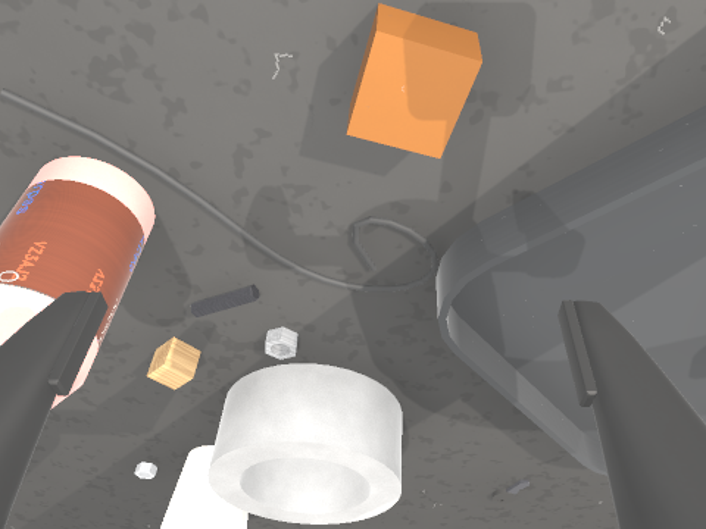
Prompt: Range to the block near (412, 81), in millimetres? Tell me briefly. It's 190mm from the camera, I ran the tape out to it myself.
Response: 190mm from the camera.

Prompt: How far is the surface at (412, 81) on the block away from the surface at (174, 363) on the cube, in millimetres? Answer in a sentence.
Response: I get 209mm.

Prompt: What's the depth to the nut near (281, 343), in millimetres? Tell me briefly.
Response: 316mm from the camera.

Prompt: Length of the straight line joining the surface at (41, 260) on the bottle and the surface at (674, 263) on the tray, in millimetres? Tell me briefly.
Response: 258mm

